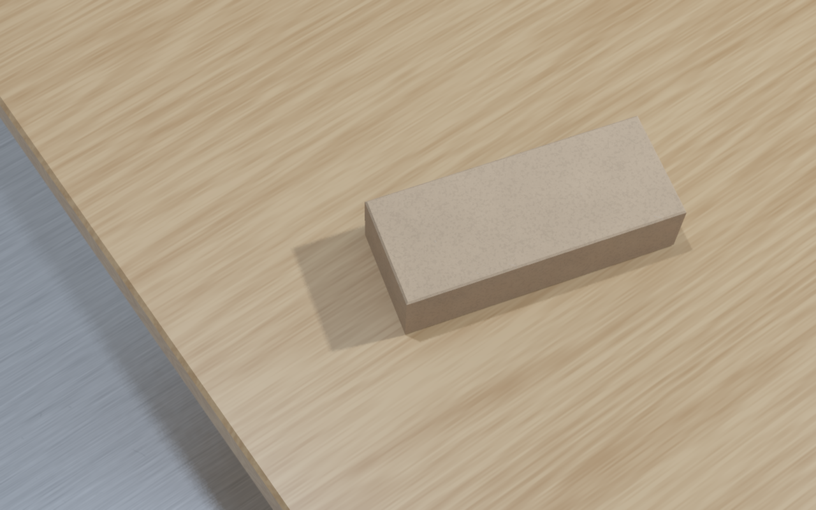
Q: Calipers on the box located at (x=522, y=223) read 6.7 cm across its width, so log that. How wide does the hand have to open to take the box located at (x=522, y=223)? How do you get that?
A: Actual size ~ 6.7 cm (your figure)
There's nothing to calculate: the width is 6.7 cm.
